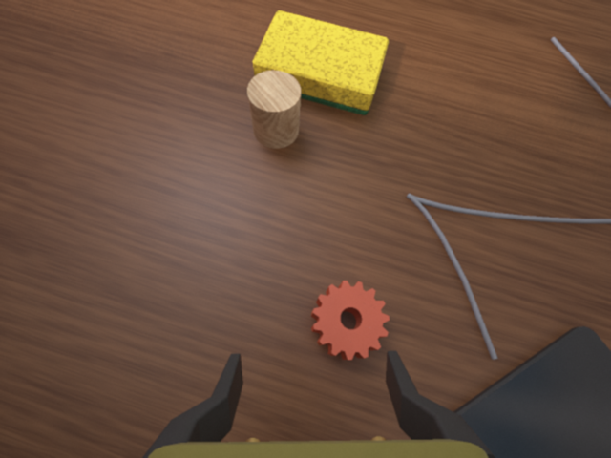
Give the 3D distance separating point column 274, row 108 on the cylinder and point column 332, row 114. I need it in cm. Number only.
7.9
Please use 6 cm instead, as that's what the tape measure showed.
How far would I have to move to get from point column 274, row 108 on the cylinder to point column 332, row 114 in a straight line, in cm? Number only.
6
